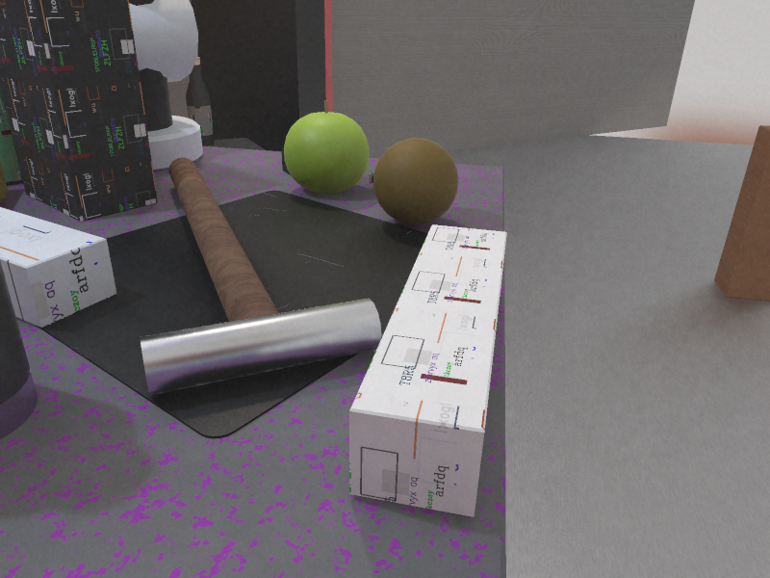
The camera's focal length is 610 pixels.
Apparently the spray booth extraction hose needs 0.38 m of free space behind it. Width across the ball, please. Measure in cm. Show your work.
Depth ≈ 45.9 cm
Endpoints: (373, 181), (457, 181)
Size in the image = 457 - 373 = 84 px
Real size = depth × size in the image / focal length = 45.9 × 84 / 610 = 6.3 cm
